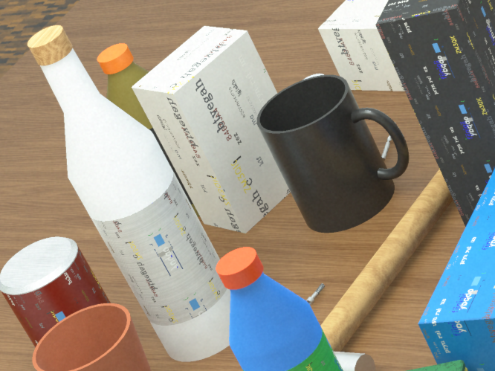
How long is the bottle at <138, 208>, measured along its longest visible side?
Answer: Approx. 0.31 meters.
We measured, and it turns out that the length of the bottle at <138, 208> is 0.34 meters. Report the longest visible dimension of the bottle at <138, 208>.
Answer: 0.34 meters.
